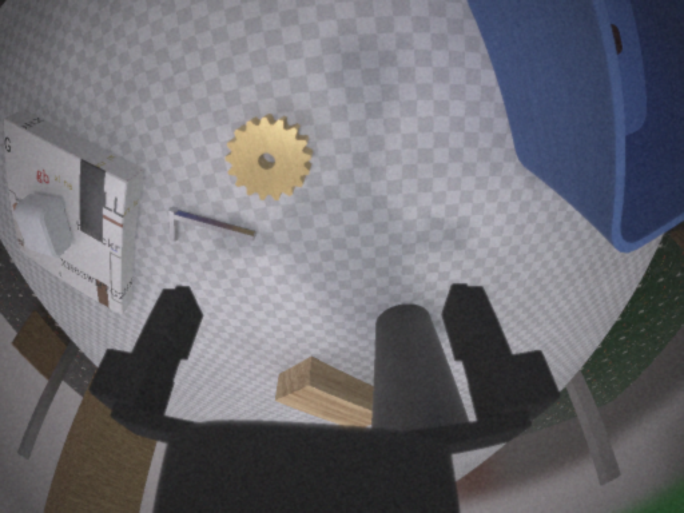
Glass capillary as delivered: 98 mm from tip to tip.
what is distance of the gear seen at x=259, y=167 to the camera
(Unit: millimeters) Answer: Looks like 145 mm.
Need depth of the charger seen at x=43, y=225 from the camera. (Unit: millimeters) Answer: Somewhere near 123 mm.
